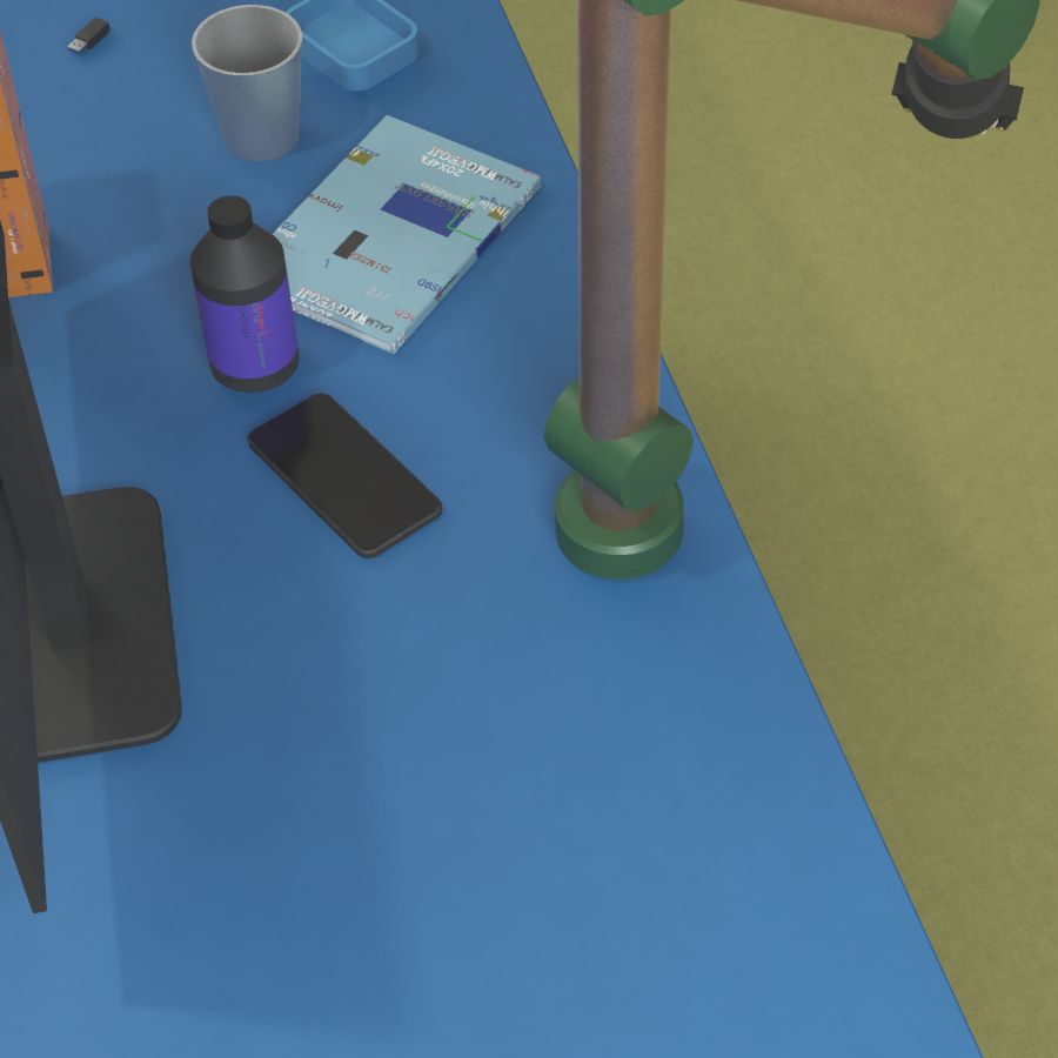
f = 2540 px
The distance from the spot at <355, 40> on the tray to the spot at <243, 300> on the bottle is 0.4 metres.
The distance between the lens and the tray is 2.1 metres.
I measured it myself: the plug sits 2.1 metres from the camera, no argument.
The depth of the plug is 2.1 metres.
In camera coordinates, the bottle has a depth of 1.8 metres.
